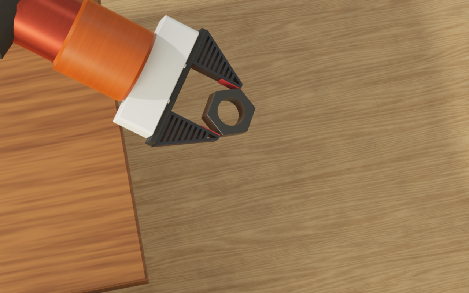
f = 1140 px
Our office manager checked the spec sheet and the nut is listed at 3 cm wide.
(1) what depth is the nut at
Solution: 71.9 cm
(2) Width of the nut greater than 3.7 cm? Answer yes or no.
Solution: no
